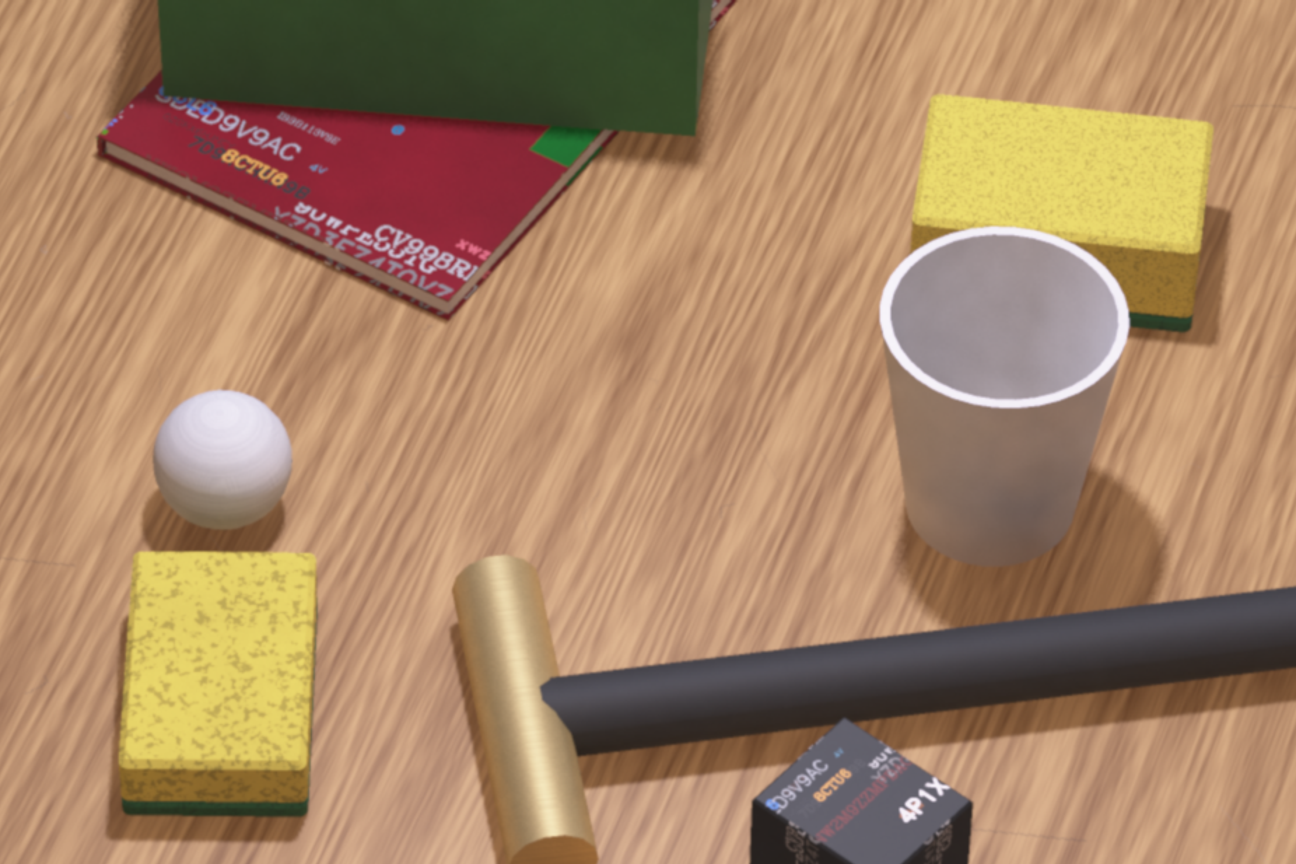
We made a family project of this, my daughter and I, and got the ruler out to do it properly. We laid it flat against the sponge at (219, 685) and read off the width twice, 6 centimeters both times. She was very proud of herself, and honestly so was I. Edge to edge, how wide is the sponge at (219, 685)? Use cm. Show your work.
Real size = 6.0 cm, as given
Answer: 6.0 cm
